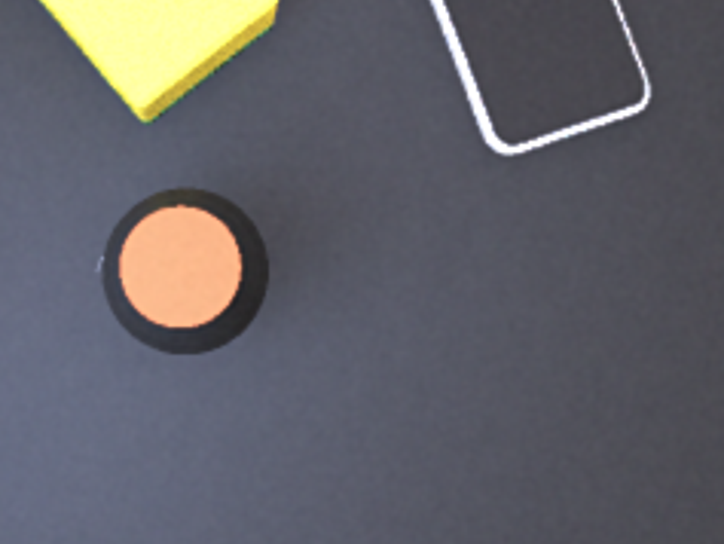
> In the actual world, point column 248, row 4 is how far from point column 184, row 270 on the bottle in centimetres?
13.1 cm
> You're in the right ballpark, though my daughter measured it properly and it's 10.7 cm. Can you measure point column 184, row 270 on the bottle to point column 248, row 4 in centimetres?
10.7 cm
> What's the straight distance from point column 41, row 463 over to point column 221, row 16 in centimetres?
14.6 cm
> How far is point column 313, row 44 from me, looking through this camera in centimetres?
30.3 cm
